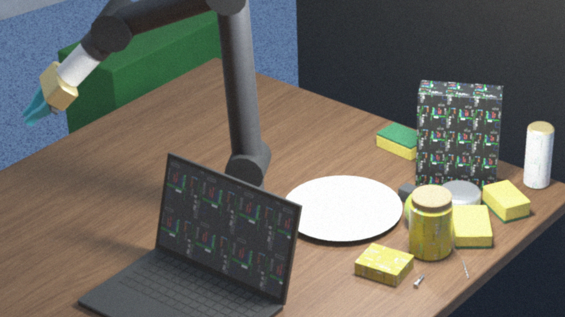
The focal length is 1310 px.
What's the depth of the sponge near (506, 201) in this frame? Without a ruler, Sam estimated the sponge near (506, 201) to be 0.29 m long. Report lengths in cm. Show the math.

Actual size ≈ 9.7 cm
Opposite edges: (489, 184), (522, 218)
Size in the image = √((522 − 489)² + (218 − 184)²) = 47 px
Distance from the camera = focal length × actual size ÷ size in the image = 1310 × 9.7 ÷ 47 = 270.4 cm
